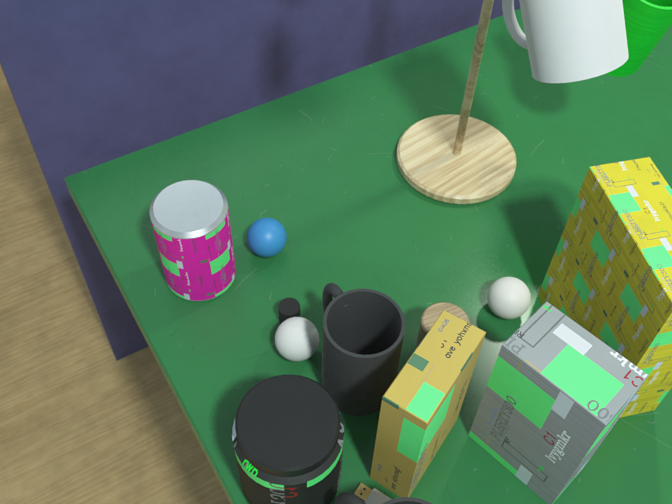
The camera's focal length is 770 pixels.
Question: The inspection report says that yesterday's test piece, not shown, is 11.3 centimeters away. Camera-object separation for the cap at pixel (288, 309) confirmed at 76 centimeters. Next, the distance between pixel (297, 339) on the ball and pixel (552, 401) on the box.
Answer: around 24.7 centimeters

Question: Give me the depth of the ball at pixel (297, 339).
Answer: around 72.2 centimeters

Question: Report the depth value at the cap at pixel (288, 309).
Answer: 76 centimeters

